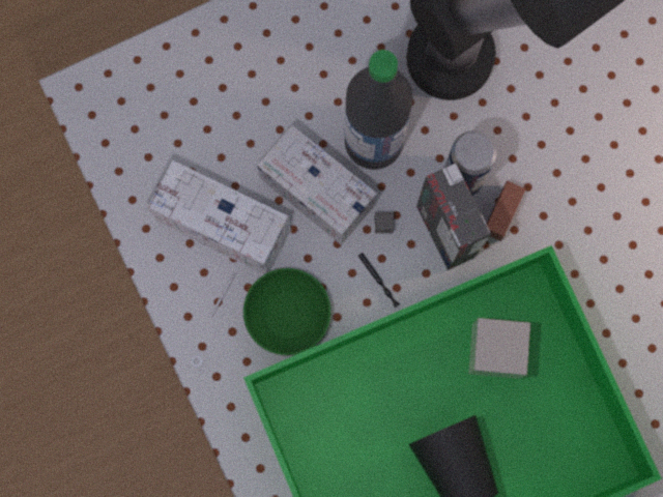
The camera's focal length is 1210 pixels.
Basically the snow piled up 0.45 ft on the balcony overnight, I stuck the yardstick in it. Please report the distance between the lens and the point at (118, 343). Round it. Its depth is about 7 ft.
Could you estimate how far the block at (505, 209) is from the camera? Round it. Around 5 ft.
